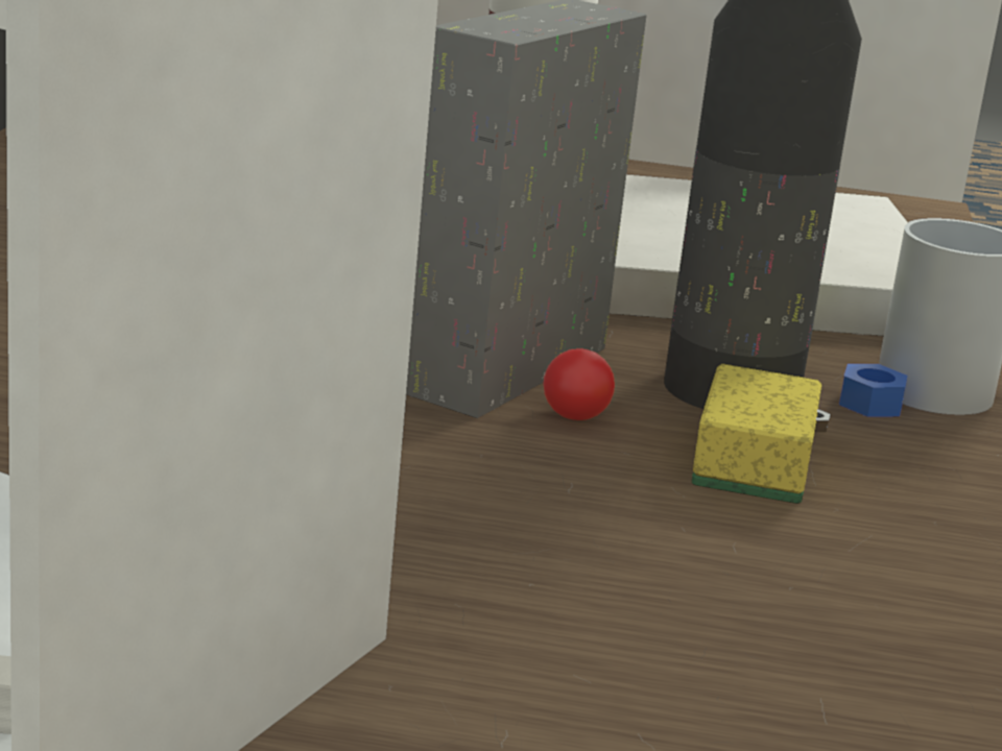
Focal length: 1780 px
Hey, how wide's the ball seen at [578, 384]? Around 4.2cm, I'd say.
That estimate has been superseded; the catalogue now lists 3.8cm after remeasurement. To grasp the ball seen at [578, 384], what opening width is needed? No need to estimate: it's 3.8cm.
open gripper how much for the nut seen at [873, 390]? 3.4cm
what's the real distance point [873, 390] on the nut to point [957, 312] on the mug Straight line: 6.5cm.
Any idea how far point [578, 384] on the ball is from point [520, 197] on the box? 10.4cm
